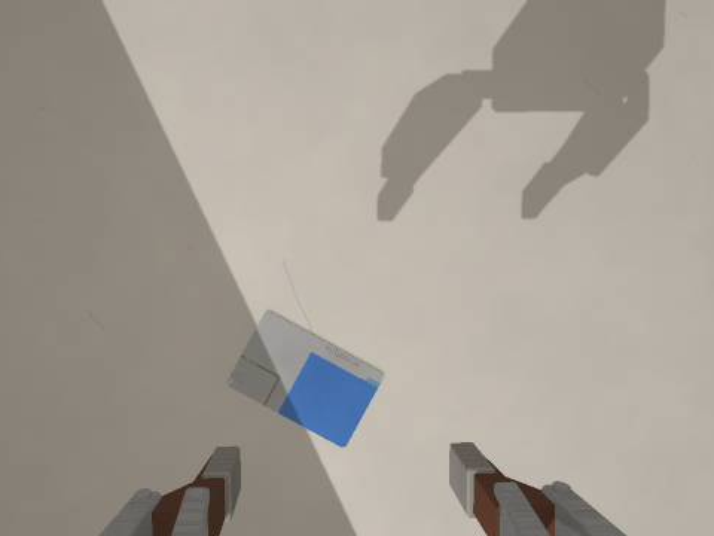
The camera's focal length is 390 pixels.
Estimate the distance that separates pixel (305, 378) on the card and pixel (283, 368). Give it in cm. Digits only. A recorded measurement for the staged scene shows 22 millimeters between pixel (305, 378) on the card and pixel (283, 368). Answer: 2.2
